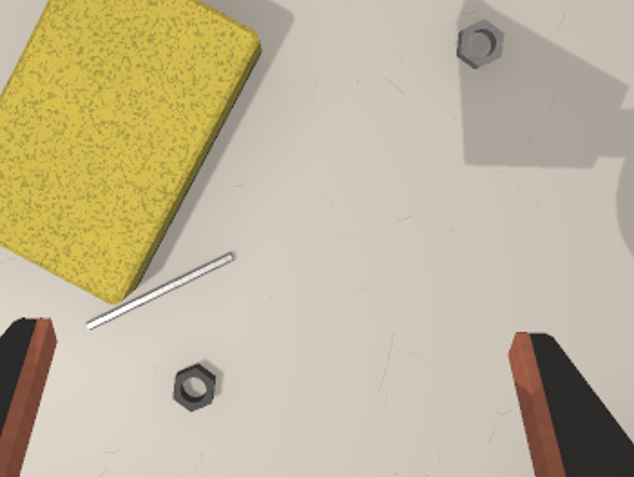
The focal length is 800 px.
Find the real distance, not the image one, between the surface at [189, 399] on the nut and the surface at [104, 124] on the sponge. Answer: 117 mm
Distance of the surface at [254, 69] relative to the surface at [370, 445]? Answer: 162 mm
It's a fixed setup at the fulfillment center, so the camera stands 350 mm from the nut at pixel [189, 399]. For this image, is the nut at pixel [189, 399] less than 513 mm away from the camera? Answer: Yes
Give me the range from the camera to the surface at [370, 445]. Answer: 361 mm
